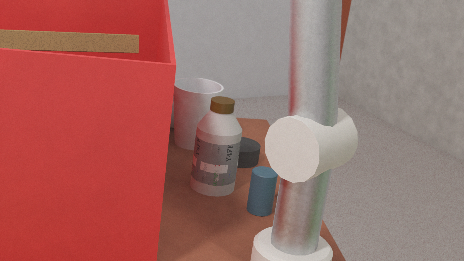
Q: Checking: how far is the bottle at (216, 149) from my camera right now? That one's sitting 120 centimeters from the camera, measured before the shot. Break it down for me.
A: Depth ≈ 120.0 cm (as stated)
Answer: 120.0 cm
